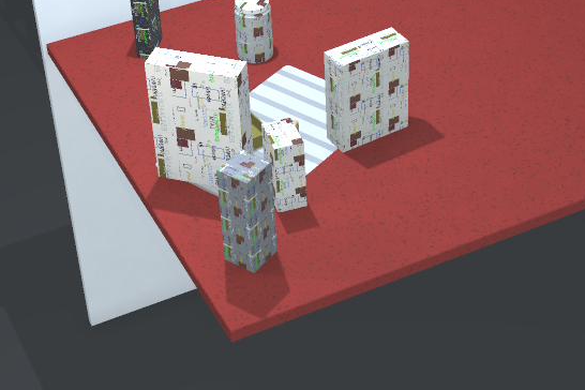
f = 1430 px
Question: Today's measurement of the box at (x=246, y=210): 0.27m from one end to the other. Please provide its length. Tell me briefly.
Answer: The stated value is 0.27m.

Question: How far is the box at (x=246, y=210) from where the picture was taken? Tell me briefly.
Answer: The camera is 2.96m from the box at (x=246, y=210).

